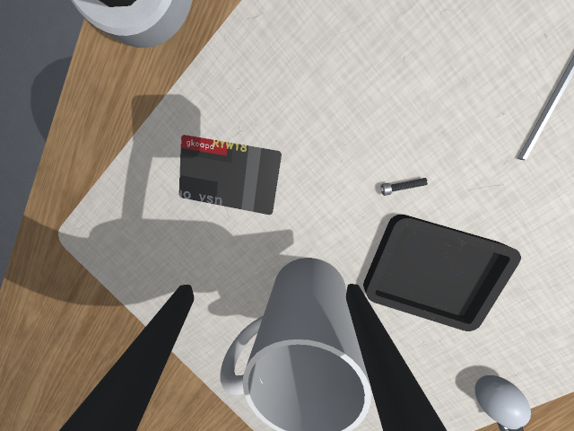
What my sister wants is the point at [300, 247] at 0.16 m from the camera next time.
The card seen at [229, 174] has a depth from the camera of 0.19 m.
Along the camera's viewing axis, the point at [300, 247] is 0.19 m out.
